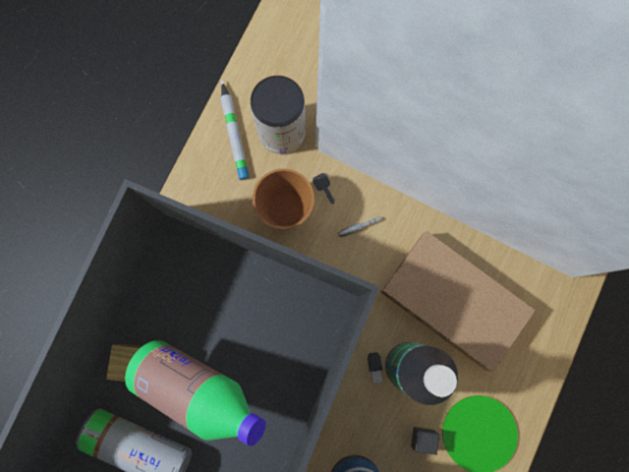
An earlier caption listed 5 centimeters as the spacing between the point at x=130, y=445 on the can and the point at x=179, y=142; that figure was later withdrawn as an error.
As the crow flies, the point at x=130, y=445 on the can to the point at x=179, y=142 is 107.9 centimeters.
